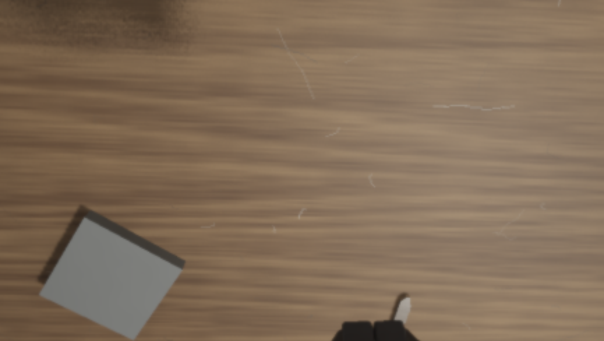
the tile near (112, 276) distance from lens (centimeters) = 24
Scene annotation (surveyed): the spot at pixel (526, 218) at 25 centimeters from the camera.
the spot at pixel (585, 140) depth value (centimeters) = 24
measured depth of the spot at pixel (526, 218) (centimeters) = 25
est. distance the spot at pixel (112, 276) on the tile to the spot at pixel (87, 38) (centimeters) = 11
